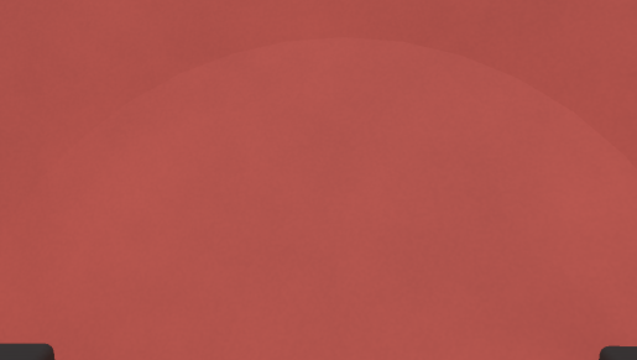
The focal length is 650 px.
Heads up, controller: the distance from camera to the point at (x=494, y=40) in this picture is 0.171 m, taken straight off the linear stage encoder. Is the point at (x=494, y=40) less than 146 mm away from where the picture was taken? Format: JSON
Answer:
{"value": false}
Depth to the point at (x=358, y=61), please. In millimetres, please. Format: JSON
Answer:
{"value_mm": 178}
